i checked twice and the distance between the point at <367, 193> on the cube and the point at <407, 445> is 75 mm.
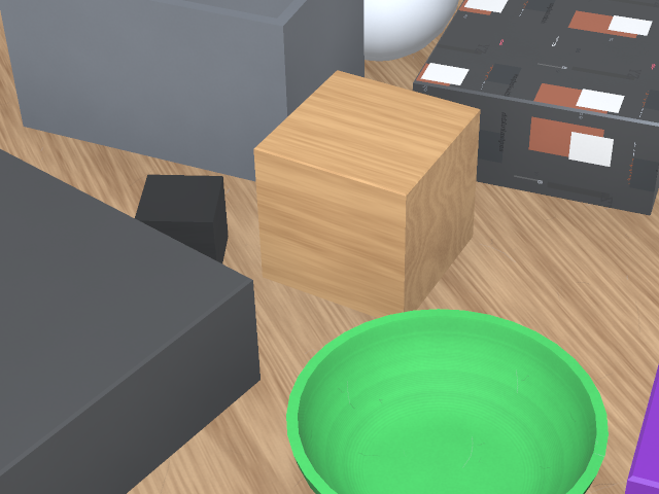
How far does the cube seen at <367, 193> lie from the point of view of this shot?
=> ~390 mm
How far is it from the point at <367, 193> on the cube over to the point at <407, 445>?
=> 75 mm
